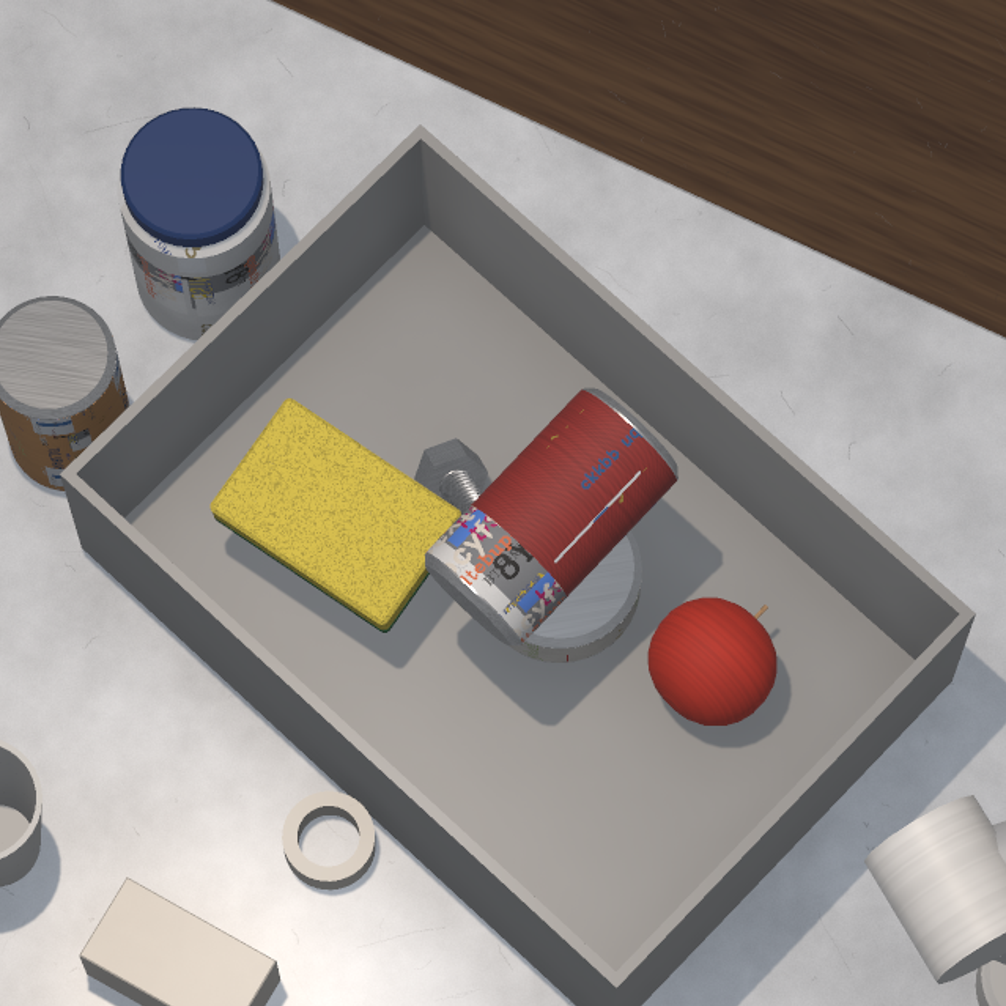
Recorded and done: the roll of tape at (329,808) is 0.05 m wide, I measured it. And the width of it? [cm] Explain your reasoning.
Real size = 5.0 cm (your figure)
So the width is 5.0 cm.
